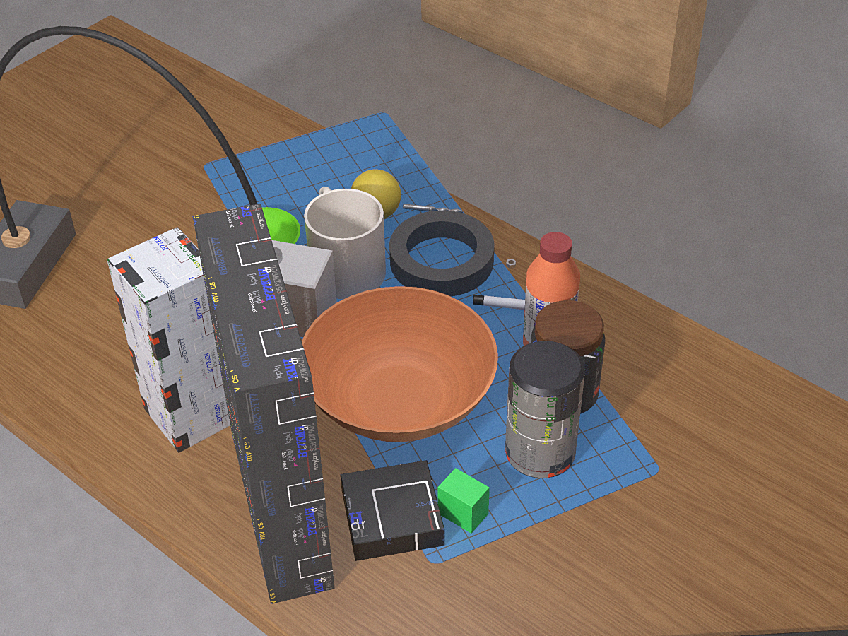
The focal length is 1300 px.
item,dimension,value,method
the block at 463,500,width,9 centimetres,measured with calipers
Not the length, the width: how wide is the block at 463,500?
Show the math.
Real span ≈ 9.0 cm (from the question)
No estimate is needed, so the answer is 9.0 cm.
